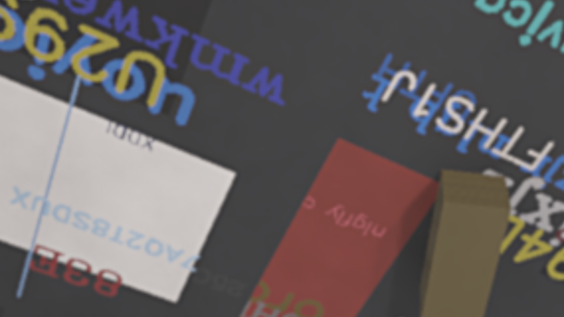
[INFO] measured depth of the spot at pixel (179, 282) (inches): 17
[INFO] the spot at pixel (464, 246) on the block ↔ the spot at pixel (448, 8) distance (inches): 5
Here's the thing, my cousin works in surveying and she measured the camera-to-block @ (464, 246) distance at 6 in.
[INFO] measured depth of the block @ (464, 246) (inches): 6
